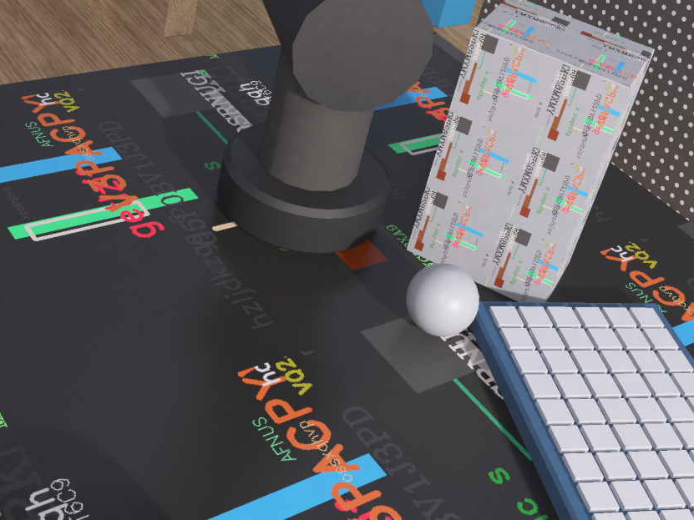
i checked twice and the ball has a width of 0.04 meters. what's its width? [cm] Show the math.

Actual span = 4.0 cm (from the question)
So the width is 4.0 cm.
